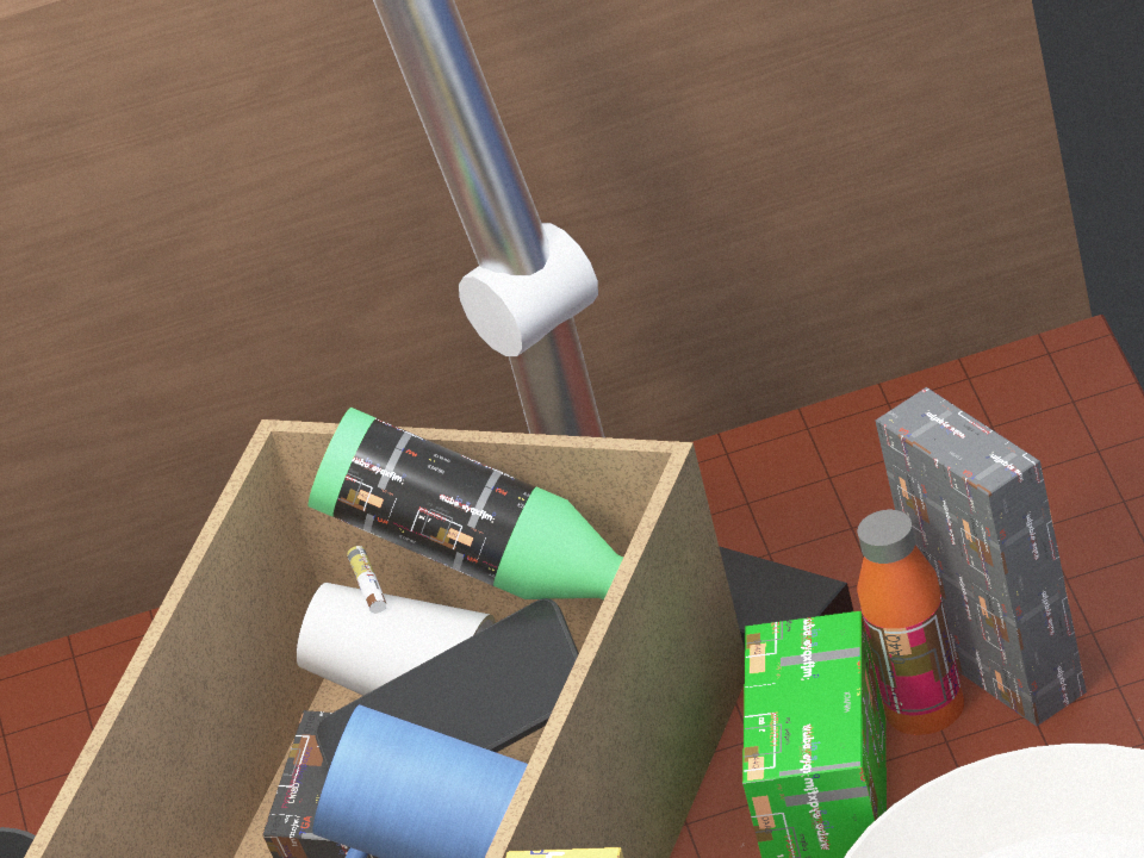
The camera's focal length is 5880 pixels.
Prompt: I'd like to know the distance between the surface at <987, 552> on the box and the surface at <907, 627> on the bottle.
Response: About 0.2 feet.

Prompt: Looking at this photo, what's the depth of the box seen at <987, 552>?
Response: About 10.5 feet.

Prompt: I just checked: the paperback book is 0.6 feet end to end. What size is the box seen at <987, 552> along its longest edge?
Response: About 0.6 feet.

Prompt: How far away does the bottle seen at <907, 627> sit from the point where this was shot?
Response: About 10.6 feet.

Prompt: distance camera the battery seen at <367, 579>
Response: About 10.7 feet.

